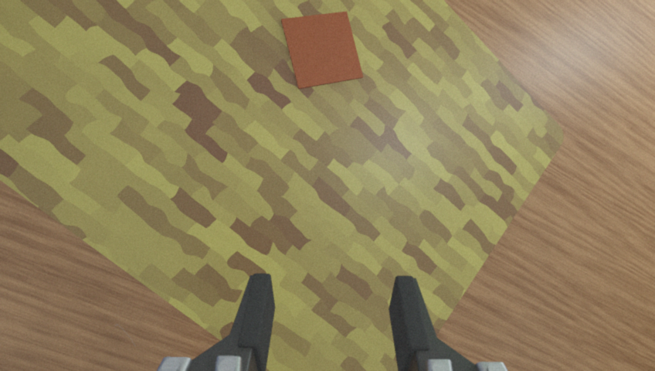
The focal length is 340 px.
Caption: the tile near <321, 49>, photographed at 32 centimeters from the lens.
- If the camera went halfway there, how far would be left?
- 16 centimeters.
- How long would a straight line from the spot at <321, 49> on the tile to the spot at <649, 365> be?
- 54 centimeters.
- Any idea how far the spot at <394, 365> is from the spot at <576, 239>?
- 26.1 centimeters.
